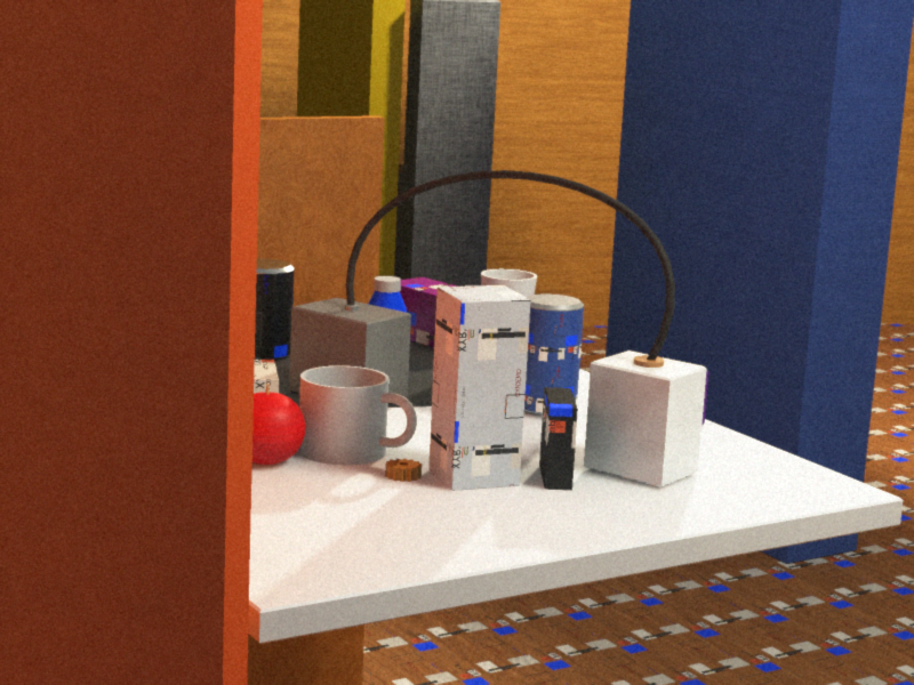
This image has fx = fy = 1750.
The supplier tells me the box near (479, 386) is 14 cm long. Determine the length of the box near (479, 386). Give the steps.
True size = 14.0 cm (given)
So the length is 14.0 cm.
